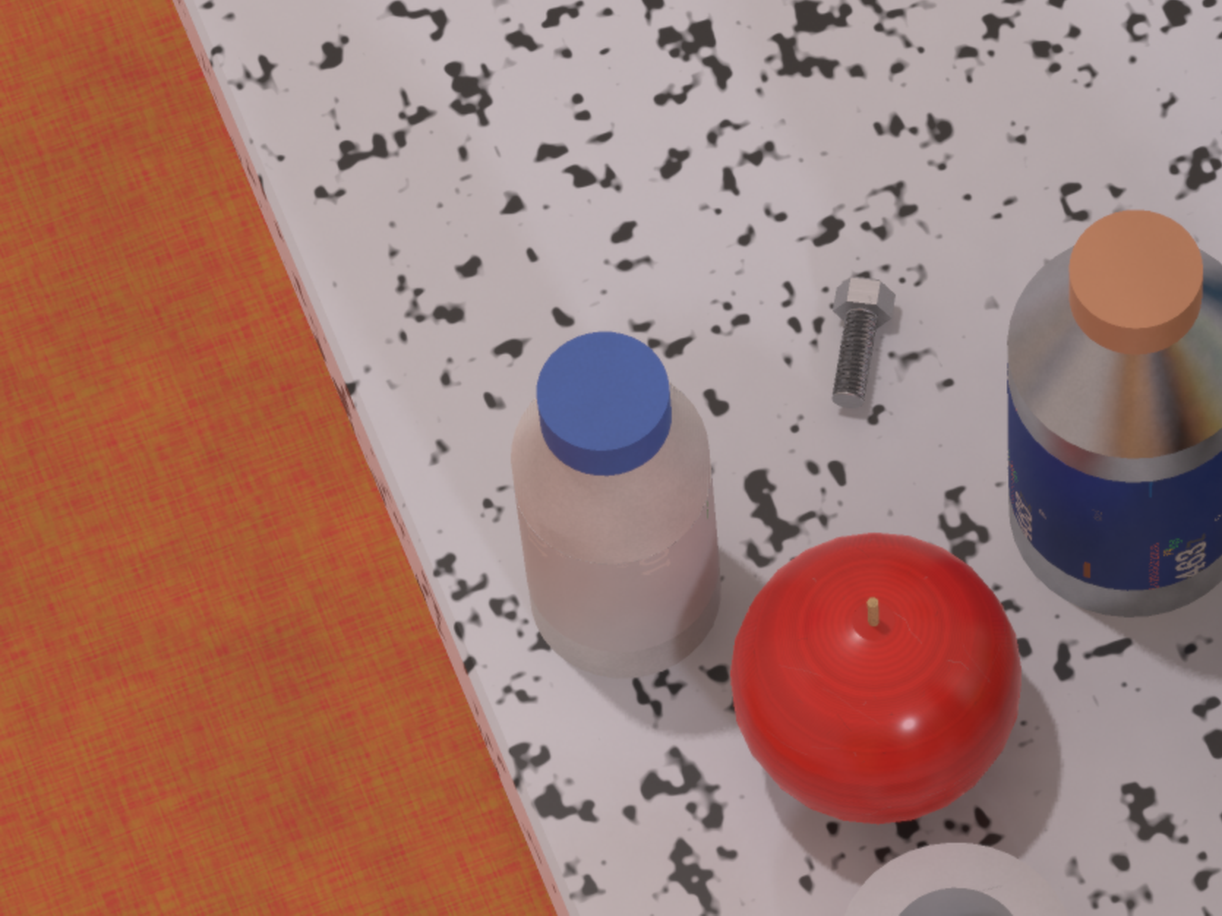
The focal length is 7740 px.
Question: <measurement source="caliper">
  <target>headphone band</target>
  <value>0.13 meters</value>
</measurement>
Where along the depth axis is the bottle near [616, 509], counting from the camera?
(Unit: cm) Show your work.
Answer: Physical span ~ 4.5 cm
Endpoints: (519, 516), (713, 492)
Span in pixels = sqrt((713 - 519)**2 + (516 - 492)**2) = 195 px
Distance from the camera = focal length * physical span / span in pixels = 7740 * 4.5 / 195 = 178.6 cm
